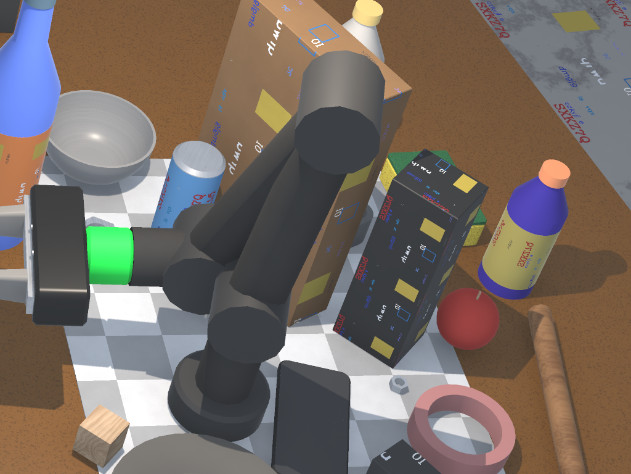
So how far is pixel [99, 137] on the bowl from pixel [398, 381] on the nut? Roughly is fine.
42 cm
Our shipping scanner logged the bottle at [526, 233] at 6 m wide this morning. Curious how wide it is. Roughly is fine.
I think there's been a mix-up: it looks like 6 cm, not 6 m.
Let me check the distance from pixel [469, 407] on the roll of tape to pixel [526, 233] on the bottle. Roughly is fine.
21 cm
